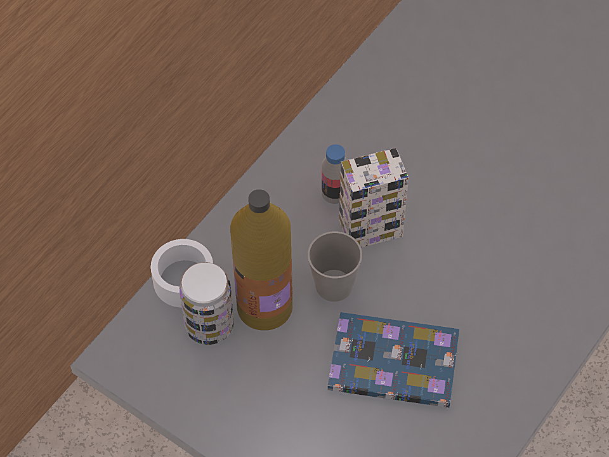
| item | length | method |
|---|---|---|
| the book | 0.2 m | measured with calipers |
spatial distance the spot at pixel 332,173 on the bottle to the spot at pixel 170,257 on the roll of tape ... 0.3 m.
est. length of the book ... 0.2 m.
